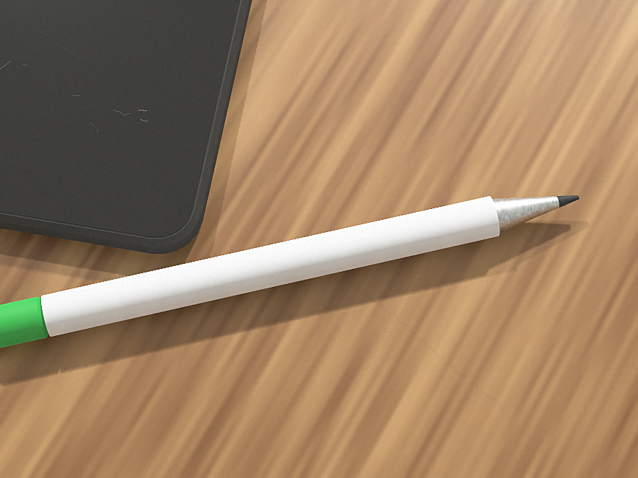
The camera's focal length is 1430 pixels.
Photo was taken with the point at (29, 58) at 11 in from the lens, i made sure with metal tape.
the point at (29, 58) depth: 11 in
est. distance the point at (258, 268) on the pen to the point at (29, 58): 2.5 in
